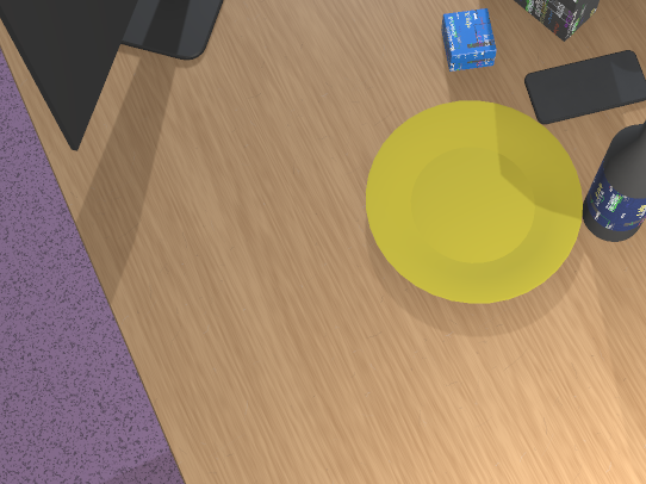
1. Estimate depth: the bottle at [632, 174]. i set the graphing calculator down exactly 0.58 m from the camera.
Approximately 1.37 m.
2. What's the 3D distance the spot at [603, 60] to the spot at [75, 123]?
Approximately 0.68 m.
